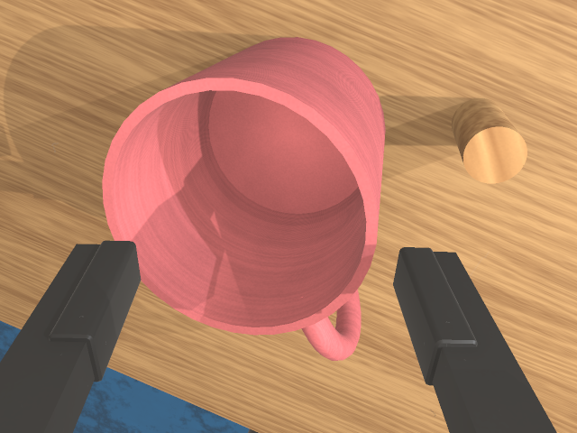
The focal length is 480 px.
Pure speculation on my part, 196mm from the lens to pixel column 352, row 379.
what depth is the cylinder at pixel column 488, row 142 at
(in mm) 154mm
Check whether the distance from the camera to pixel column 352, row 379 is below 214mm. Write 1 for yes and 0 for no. 0
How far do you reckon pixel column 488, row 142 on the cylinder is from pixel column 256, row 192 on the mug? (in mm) 104mm
